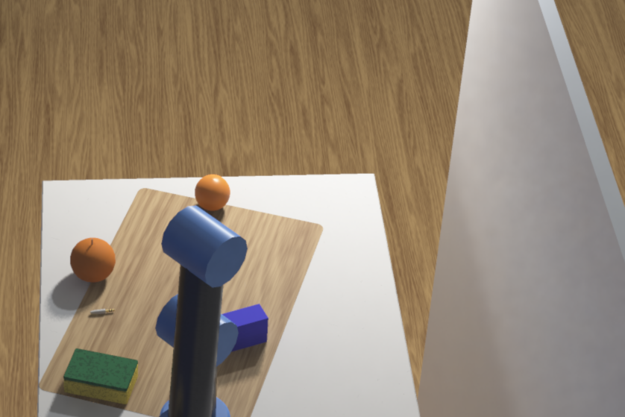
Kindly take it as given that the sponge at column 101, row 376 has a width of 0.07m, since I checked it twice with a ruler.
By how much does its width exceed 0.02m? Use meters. 0.05m
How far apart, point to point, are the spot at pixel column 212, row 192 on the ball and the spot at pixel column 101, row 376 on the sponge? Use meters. roughly 0.44m
